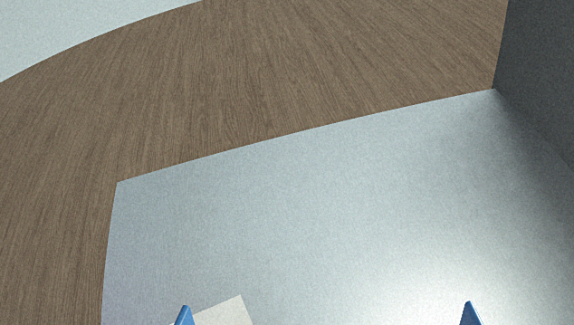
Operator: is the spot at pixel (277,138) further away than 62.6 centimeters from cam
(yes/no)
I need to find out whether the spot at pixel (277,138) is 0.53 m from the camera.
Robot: yes
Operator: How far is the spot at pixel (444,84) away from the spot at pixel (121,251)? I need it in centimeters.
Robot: 203.7 centimeters
